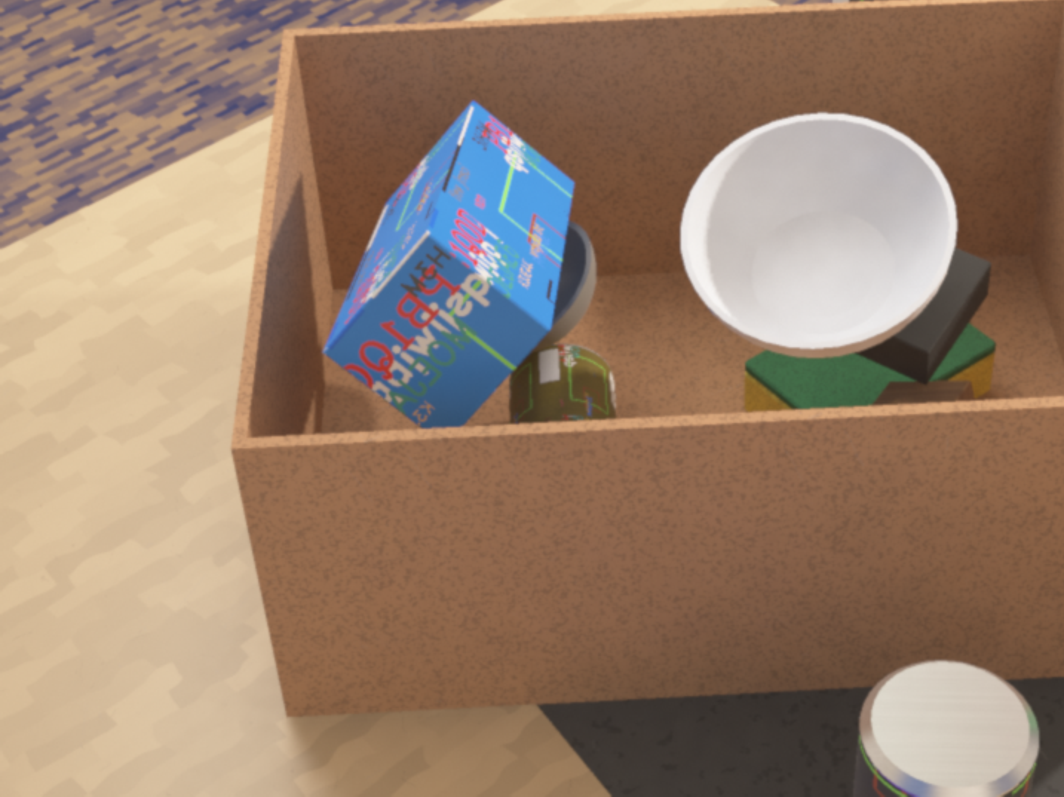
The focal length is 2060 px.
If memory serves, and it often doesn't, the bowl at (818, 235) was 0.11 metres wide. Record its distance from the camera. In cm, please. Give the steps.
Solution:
Real size ≈ 12.1 cm
Edges: (681, 235), (954, 235)
Size in pixels = 954 − 681 = 273 px
Depth = focal length × real size / size in pixels = 2060 × 12.1 / 273 = 91.3 cm
